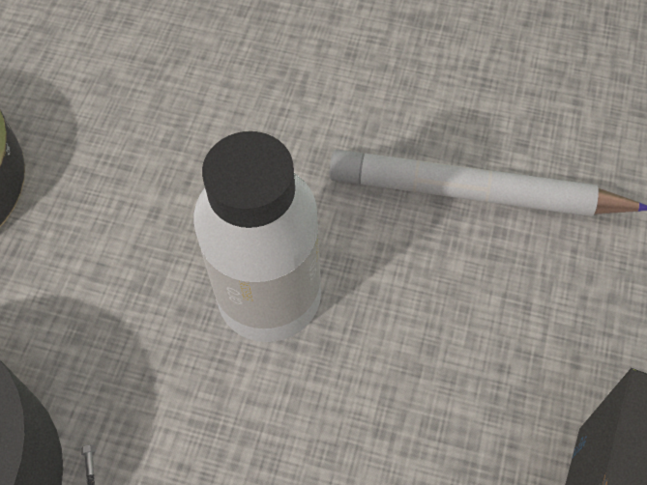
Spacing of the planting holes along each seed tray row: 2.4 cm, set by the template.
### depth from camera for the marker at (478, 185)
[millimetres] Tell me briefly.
That's 387 millimeters.

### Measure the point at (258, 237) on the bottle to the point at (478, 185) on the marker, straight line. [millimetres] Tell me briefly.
About 127 millimeters, straight-line.

